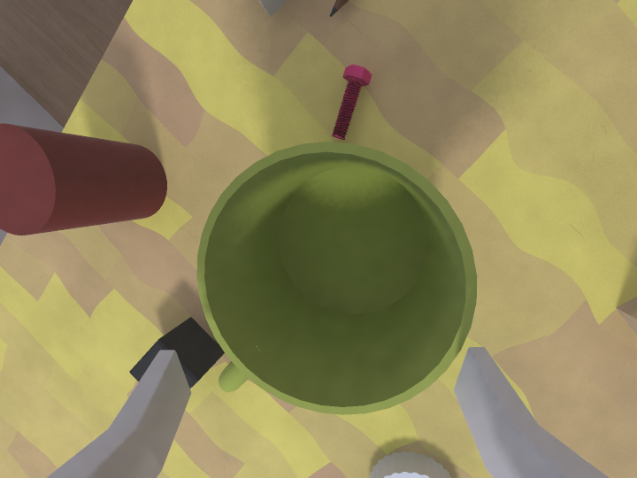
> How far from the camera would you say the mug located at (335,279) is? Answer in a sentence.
Along the camera's viewing axis, the mug located at (335,279) is 18 centimeters out.
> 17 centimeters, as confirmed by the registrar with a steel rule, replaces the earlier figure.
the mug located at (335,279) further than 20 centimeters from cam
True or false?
False
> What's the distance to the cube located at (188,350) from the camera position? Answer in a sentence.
The camera is separated from the cube located at (188,350) by 18 centimeters.
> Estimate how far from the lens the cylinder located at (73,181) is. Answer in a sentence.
Along the camera's viewing axis, the cylinder located at (73,181) is 13 centimeters out.
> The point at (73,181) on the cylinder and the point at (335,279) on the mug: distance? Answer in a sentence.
As the crow flies, the point at (73,181) on the cylinder to the point at (335,279) on the mug is 13 centimeters.
